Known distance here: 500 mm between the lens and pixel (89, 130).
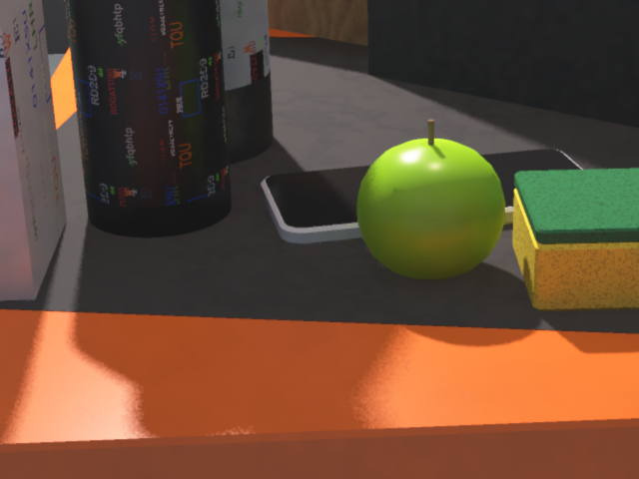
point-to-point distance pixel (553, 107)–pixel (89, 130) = 252 mm
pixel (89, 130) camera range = 500 mm
